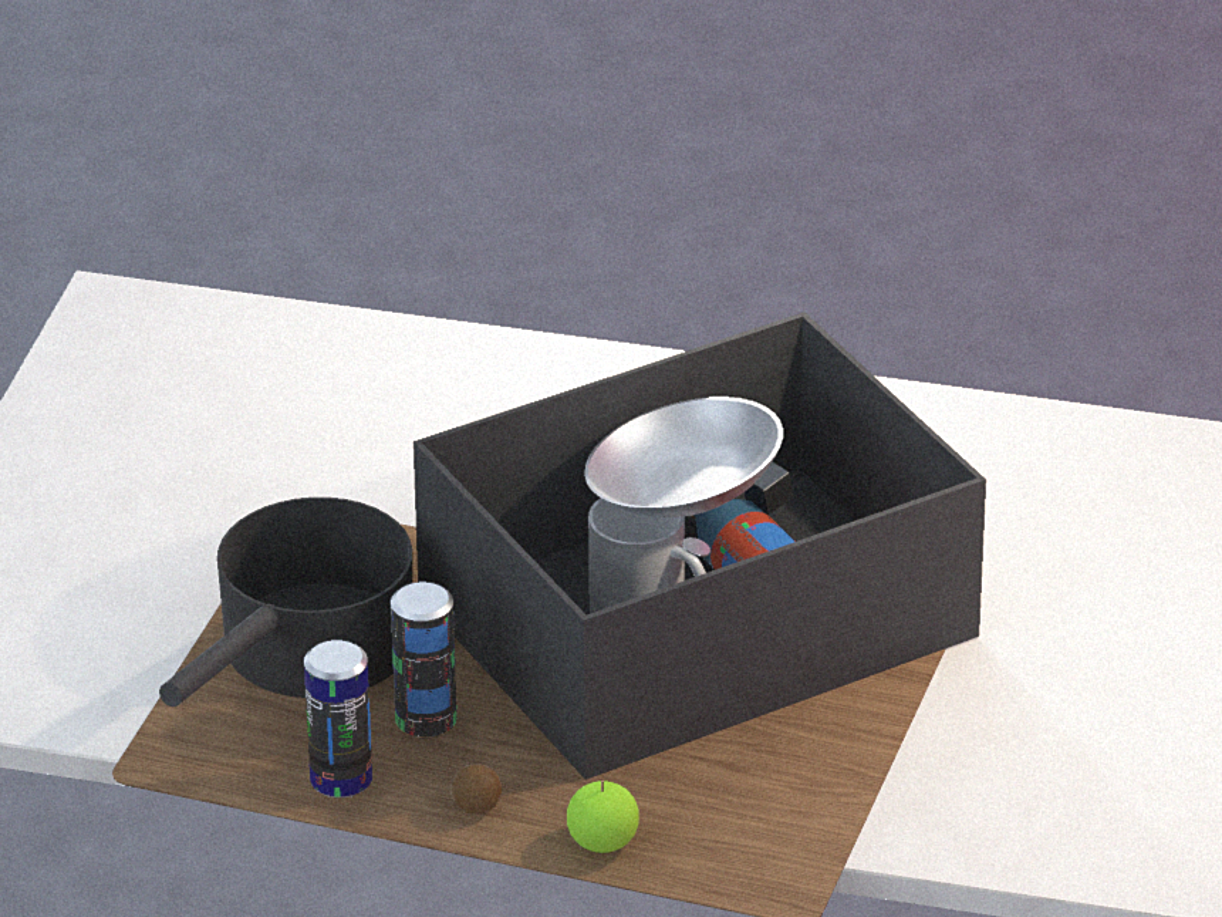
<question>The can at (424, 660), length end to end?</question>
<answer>0.14 m</answer>
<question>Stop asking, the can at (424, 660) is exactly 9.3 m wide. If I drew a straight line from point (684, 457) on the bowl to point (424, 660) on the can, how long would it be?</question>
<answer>0.35 m</answer>
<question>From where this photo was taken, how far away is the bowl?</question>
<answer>4.77 m</answer>
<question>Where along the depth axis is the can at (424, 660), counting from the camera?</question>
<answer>4.57 m</answer>
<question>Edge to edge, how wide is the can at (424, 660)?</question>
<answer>I think there's been a mix-up: it looks like 0.05 m, not 9.3 m.</answer>
